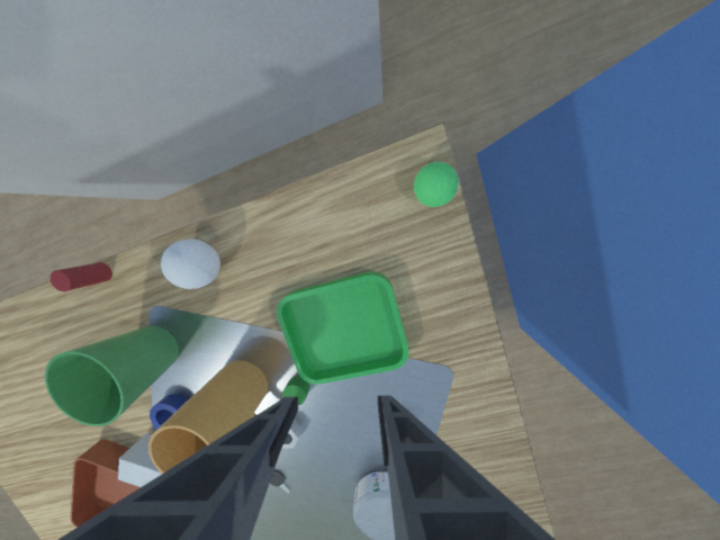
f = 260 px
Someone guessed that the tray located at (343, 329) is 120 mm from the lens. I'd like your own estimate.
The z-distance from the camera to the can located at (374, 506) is 339 mm.
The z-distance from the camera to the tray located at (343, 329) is 322 mm.
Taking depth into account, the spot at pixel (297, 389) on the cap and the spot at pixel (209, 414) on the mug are 99 mm apart.
